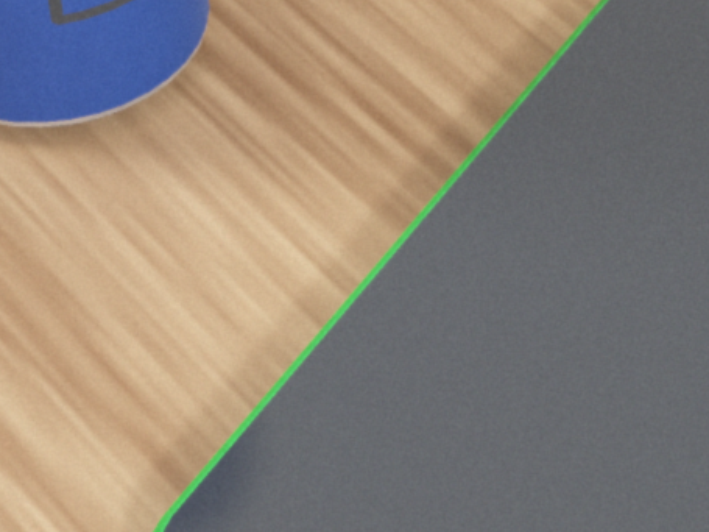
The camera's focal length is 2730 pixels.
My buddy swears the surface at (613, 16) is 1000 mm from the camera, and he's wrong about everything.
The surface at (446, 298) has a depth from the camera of 408 mm.
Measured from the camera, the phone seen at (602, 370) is 397 mm away.
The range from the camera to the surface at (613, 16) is 450 mm.
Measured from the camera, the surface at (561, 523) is 378 mm away.
